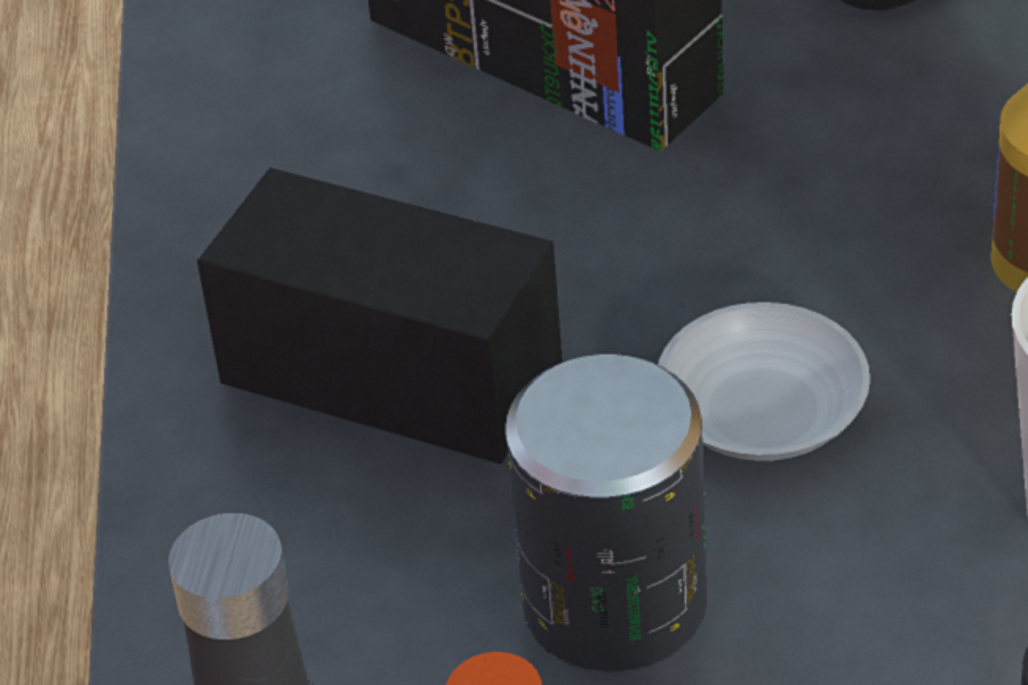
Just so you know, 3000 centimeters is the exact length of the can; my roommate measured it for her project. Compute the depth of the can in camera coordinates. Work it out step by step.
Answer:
3000 centimeters can't be right, so I'll go by the picture.
True span ≈ 12.5 cm
Opposite edges: (600, 354), (614, 671)
Span in pixels = √((614 - 600)² + (671 - 354)²) = 317 px
Focal length ≈ 2760 px
Depth = focal length × true span / span in pixels = 2760 × 12.5 / 317 = 108.8 cm
